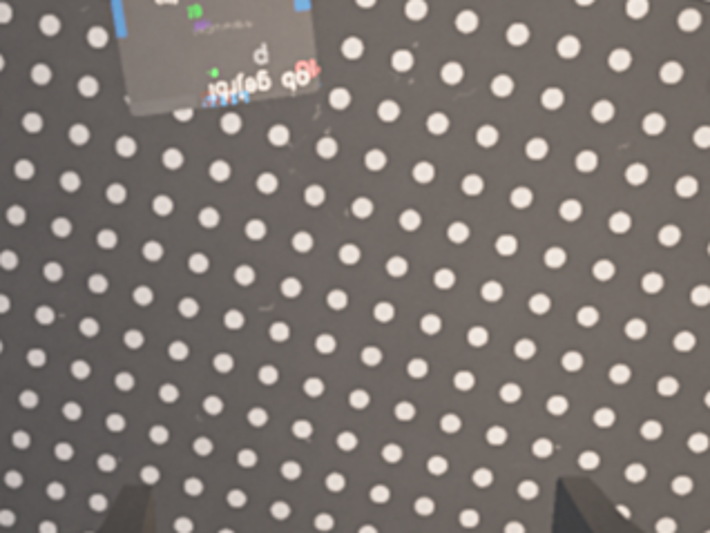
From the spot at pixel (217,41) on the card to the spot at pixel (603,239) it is 0.19m.
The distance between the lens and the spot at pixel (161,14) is 0.39m.
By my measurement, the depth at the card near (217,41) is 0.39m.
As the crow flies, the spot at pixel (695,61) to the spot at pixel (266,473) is 0.26m.
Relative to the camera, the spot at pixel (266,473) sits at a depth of 0.43m.
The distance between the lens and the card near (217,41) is 0.39m.
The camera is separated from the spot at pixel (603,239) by 0.41m.
